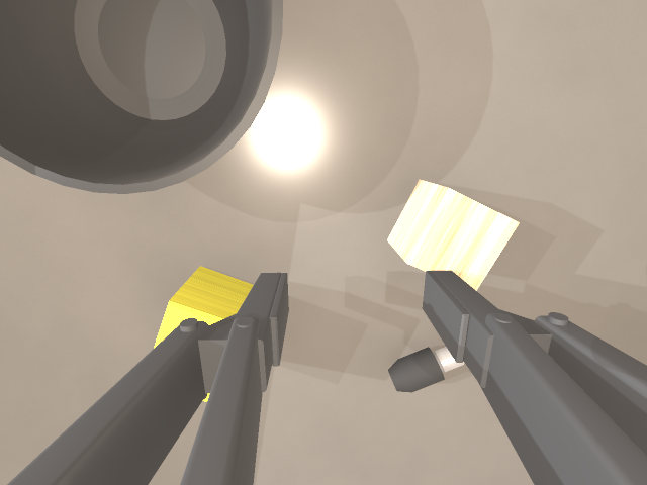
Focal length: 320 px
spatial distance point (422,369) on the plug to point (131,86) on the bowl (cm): 18.2
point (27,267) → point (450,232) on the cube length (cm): 19.2
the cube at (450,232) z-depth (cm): 12.5
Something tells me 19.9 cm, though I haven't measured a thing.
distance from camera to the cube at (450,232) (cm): 12.5
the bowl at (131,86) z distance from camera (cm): 13.1
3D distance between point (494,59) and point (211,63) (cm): 11.8
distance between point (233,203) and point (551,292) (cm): 17
